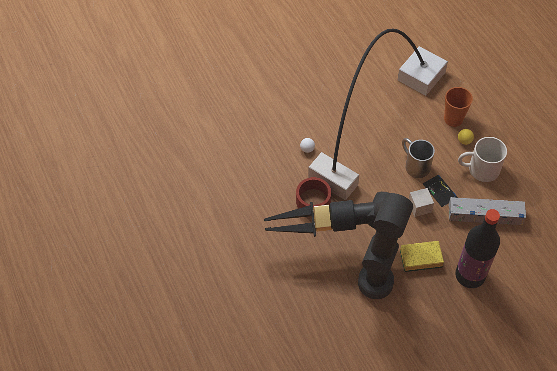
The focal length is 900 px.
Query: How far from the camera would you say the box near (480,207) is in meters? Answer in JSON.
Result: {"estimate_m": 2.3}
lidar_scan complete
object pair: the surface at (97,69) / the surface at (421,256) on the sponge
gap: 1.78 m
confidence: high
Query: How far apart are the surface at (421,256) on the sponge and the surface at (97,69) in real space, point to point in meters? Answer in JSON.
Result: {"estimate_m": 1.78}
